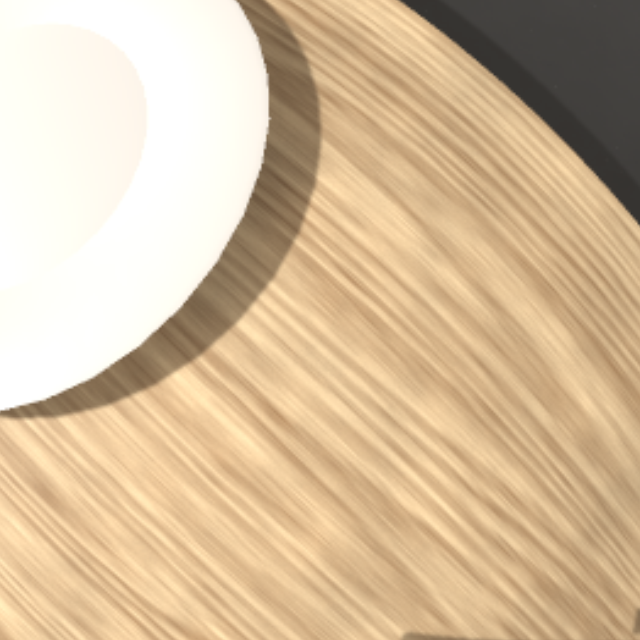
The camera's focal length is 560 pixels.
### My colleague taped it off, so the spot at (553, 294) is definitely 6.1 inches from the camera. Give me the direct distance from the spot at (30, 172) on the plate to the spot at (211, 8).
Approx. 2.8 inches

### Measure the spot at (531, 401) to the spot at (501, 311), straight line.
Approx. 1.1 inches

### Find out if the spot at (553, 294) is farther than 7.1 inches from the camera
No

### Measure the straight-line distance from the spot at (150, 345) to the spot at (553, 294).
Approx. 4.5 inches

